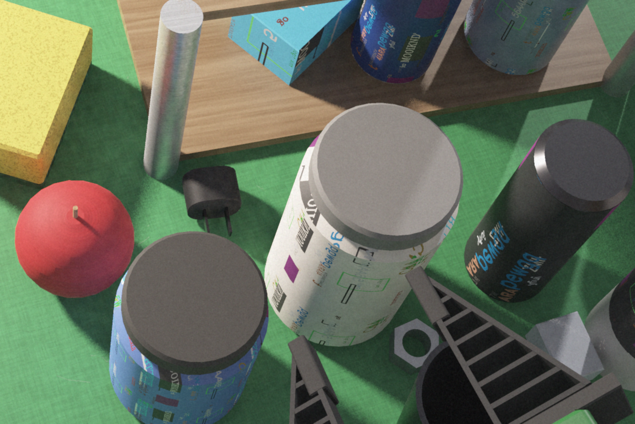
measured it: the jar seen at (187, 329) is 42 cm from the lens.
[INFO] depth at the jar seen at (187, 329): 42 cm
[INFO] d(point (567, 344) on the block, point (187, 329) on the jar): 17.4 cm
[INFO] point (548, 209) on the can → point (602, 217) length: 2 cm
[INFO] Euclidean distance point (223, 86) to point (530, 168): 15.4 cm
